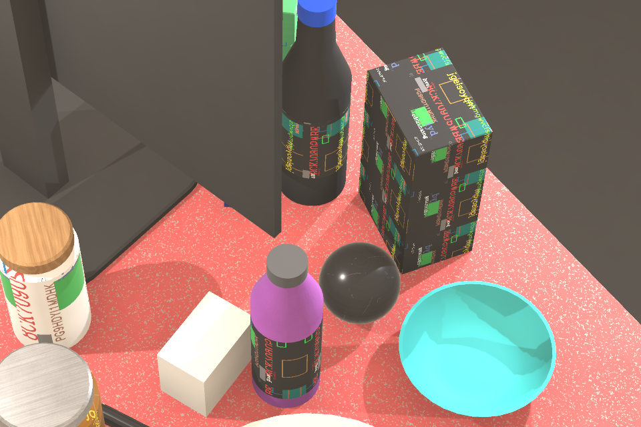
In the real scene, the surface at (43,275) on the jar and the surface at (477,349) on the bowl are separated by 0.36 m, point to point.
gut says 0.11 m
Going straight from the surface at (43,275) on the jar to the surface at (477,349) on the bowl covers 0.36 m.
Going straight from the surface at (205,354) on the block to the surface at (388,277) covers 0.16 m.
